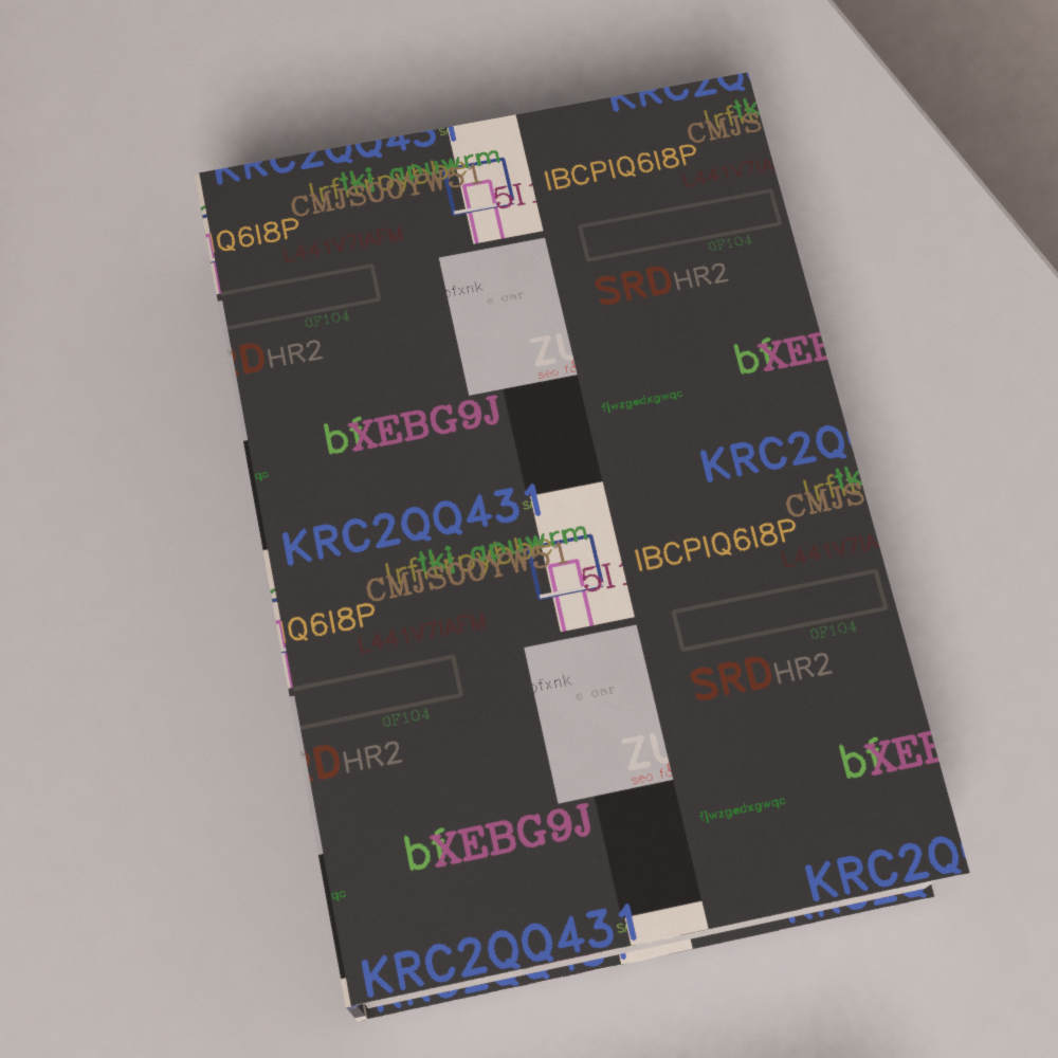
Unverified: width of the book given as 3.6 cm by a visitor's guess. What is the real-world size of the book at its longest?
17.6 cm
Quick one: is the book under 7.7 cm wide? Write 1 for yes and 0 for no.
0
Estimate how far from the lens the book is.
40.3 cm
